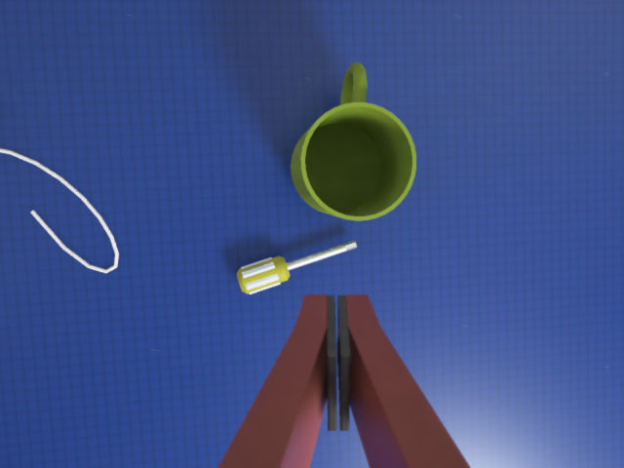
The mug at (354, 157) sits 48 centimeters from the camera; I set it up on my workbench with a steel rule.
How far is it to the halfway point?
24 centimeters
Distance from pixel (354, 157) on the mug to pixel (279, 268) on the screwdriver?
about 12 centimeters
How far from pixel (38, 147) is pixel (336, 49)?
about 26 centimeters
